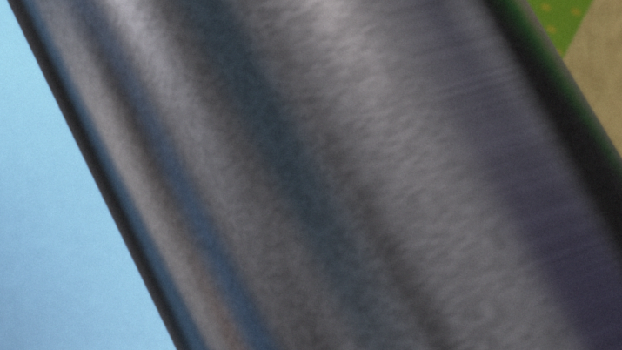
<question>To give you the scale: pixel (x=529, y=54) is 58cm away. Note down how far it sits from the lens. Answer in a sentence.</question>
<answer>The stated value is 58cm.</answer>
